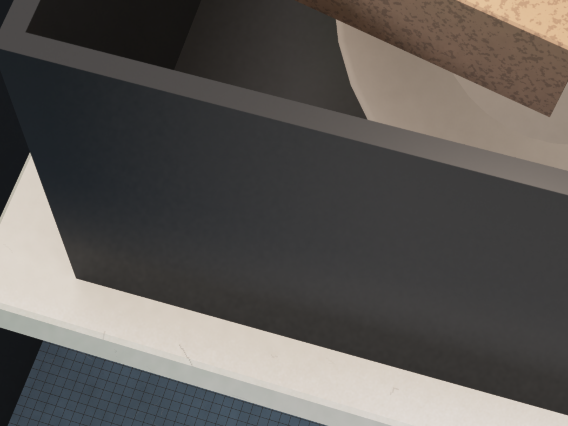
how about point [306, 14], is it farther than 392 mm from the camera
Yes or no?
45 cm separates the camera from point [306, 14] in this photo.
Yes
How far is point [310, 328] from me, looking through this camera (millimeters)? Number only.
381
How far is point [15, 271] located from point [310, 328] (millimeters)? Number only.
105
